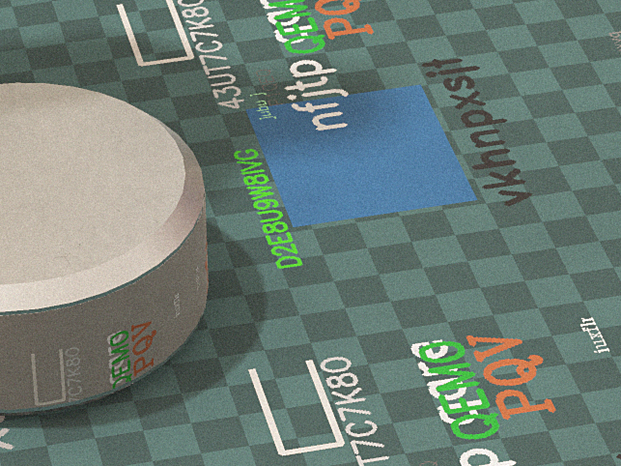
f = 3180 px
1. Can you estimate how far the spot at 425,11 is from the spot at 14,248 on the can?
17.9 cm.
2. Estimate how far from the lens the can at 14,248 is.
67.1 cm.
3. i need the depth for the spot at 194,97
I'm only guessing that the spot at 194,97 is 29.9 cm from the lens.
78.1 cm.
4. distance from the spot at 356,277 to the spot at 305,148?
5.3 cm.
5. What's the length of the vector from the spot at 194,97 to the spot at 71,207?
10.5 cm.
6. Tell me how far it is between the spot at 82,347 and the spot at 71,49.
14.8 cm.
